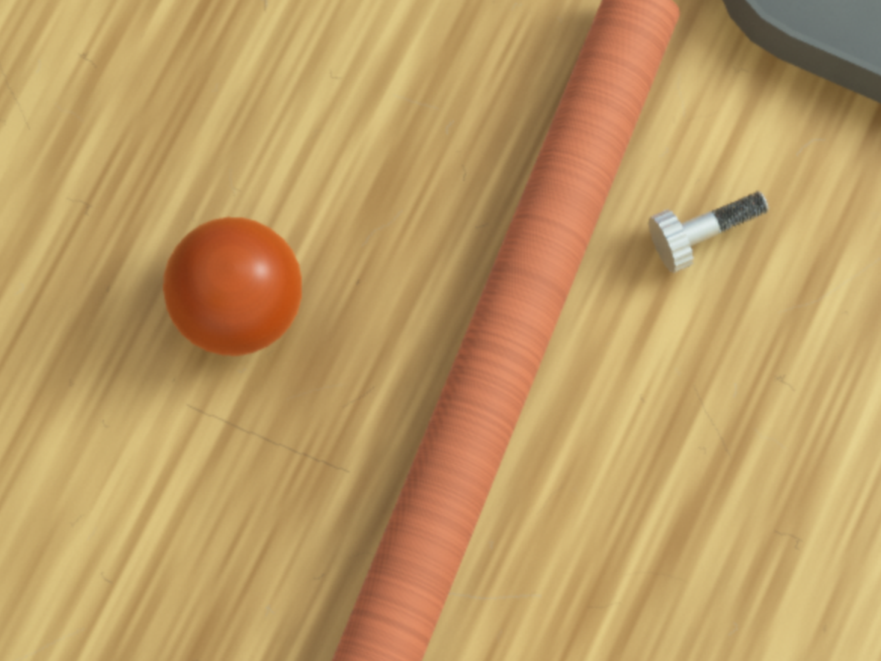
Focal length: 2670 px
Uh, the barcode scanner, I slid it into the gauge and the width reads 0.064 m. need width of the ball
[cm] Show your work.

Depth ≈ 81.0 cm
Edge pixels: (163, 286), (300, 286)
Size in the image = 300 - 163 = 137 px
Actual size = depth · size in the image / focal length = 81.0 · 137 / 2670 = 4.2 cm
